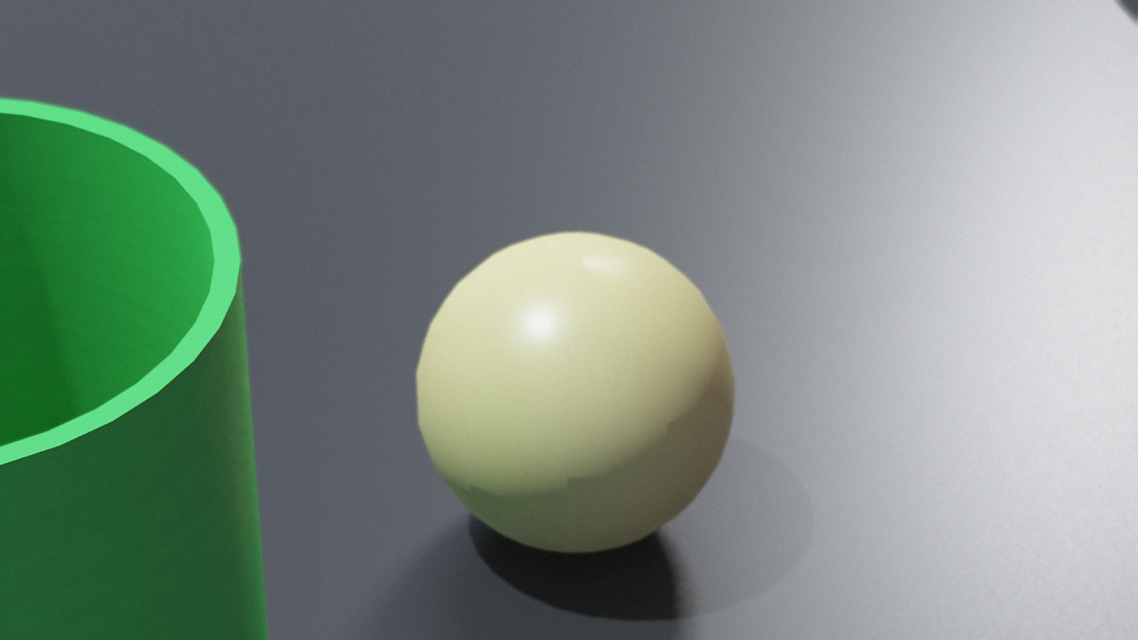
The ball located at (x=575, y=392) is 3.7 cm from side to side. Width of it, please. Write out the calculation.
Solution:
Real span = 3.7 cm (given)
Answer: 3.7 cm
